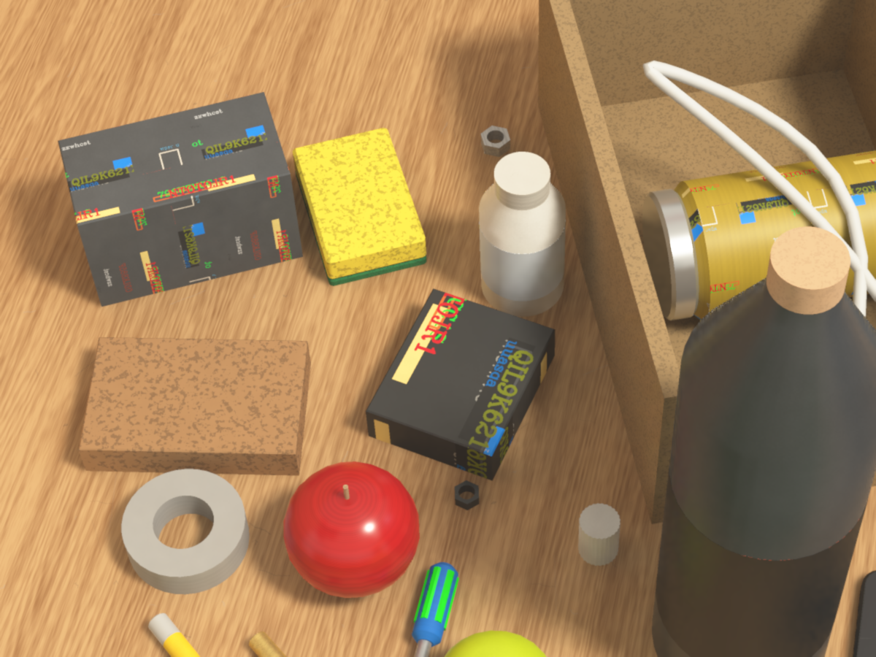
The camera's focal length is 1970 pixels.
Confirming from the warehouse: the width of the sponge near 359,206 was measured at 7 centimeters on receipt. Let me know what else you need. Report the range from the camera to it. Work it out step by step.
Actual size = 7.0 cm (your figure)
Edges: (310, 221), (408, 191)
Size in the image = √((408 − 310)² + (221 − 191)²) = 102 px
Depth = focal length × actual size / size in the image = 1970 × 7.0 / 102 = 135.2 cm
